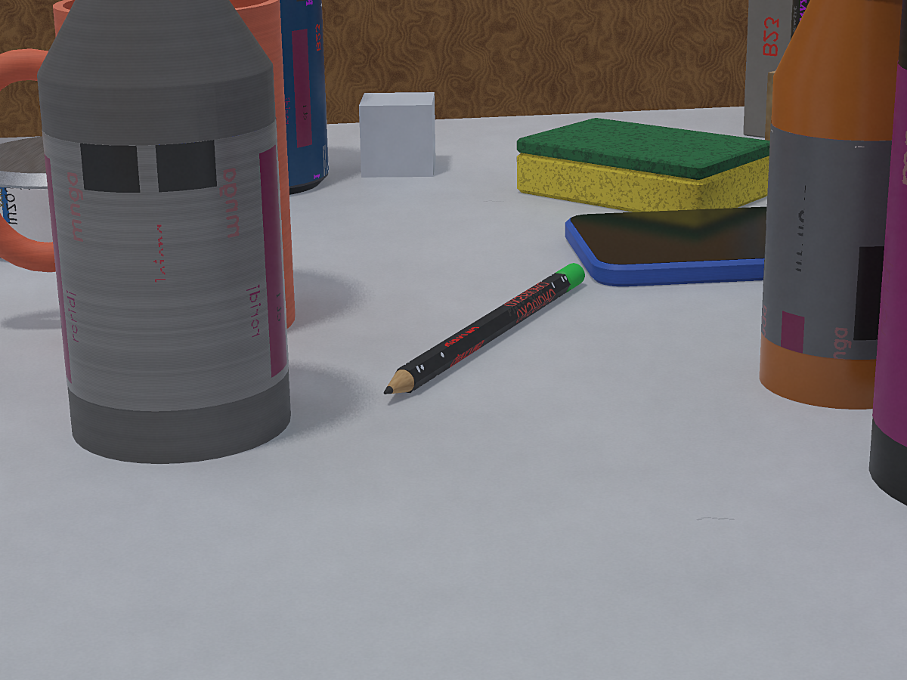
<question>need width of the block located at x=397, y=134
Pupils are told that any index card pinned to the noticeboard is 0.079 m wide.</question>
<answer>About 0.034 m.</answer>
